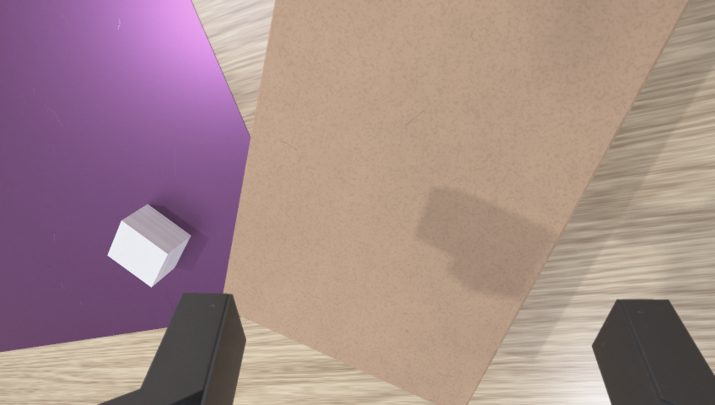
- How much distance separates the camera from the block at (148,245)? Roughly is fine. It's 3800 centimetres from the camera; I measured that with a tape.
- It looks closer to 23 centimetres, so I'd double-check that 3800 centimetres.
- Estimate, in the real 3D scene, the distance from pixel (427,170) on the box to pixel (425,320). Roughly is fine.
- Approximately 5 centimetres.
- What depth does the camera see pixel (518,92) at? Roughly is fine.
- Approximately 14 centimetres.
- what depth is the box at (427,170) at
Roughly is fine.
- Approximately 15 centimetres.
